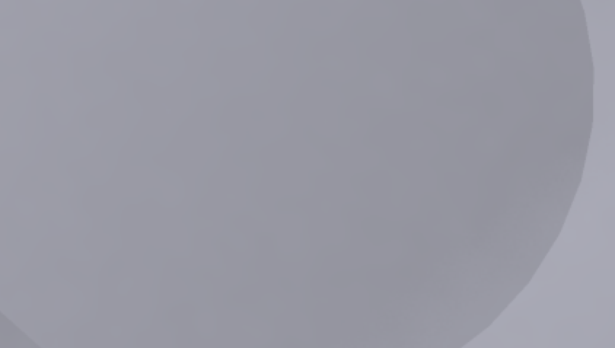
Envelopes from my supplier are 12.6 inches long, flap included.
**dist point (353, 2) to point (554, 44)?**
Measured point to point, point (353, 2) and point (554, 44) are 1.6 inches apart.

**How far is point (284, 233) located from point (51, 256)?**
As the crow flies, point (284, 233) to point (51, 256) is 1.8 inches.

